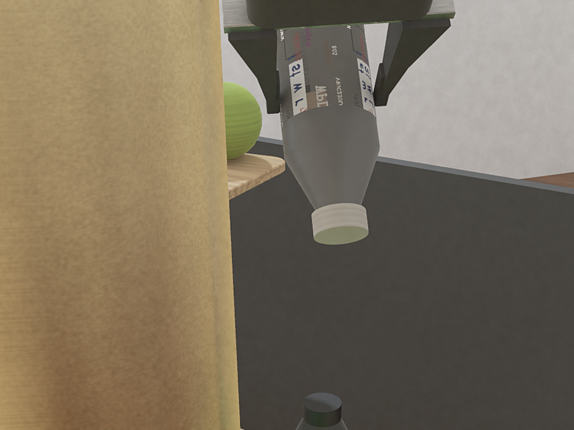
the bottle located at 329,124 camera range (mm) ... 468
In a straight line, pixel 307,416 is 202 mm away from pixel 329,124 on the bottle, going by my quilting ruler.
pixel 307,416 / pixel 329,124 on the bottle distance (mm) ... 202
